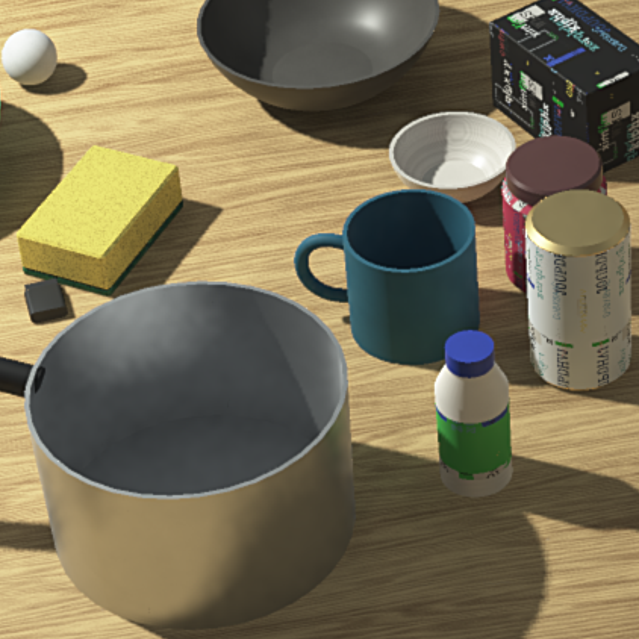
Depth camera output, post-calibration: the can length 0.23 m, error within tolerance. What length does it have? 0.23 m.
